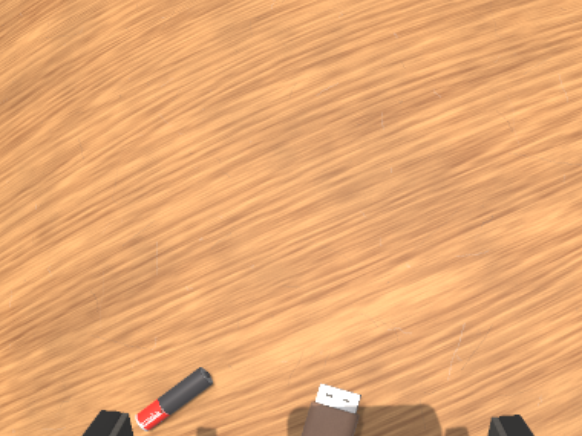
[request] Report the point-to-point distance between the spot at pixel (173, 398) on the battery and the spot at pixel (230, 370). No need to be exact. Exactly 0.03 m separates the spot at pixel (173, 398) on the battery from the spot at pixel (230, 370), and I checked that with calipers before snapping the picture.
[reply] The stated value is 0.03 m.
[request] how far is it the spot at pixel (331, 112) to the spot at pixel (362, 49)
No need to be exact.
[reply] I get 0.04 m.
